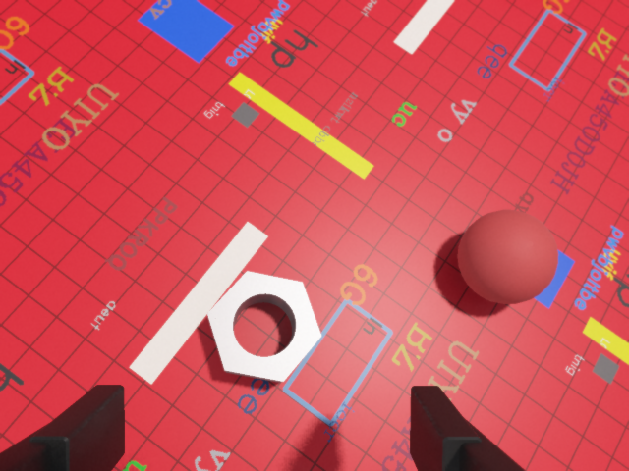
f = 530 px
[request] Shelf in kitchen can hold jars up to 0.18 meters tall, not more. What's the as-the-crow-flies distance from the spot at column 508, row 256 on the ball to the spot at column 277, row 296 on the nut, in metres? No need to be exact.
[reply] 0.09 meters.
